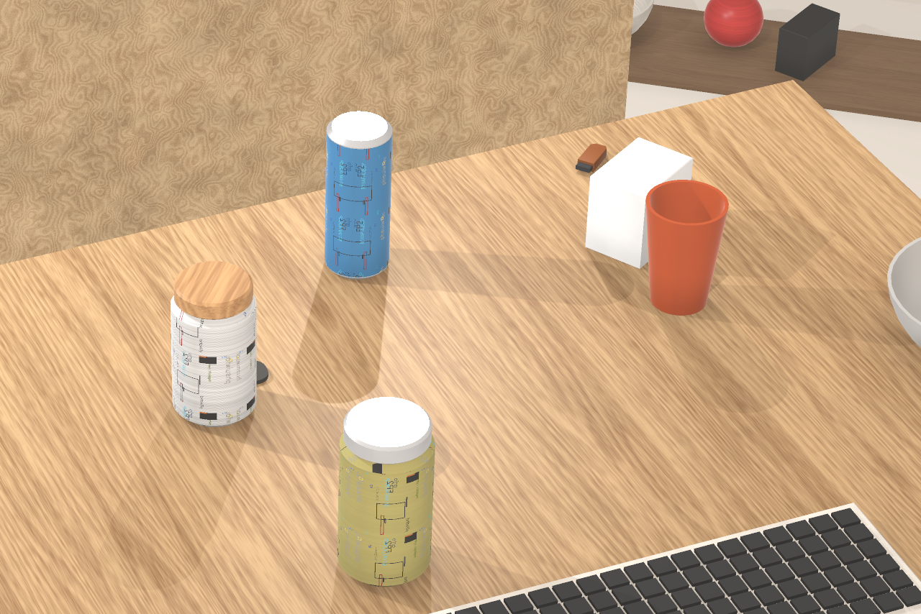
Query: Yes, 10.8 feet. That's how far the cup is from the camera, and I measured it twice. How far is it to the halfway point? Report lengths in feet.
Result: 5.4 feet.
